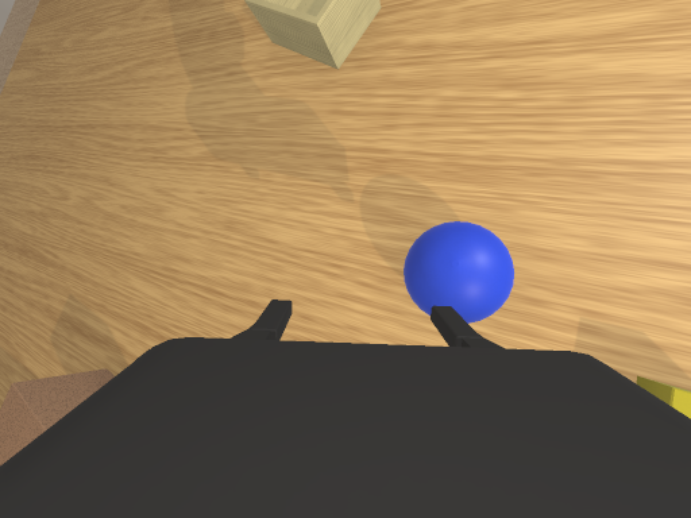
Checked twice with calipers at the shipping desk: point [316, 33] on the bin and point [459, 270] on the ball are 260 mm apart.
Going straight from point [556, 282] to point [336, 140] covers 222 mm.
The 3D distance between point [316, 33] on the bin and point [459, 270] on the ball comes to 260 mm.
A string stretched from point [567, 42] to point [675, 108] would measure 89 mm.
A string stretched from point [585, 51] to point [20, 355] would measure 752 mm.
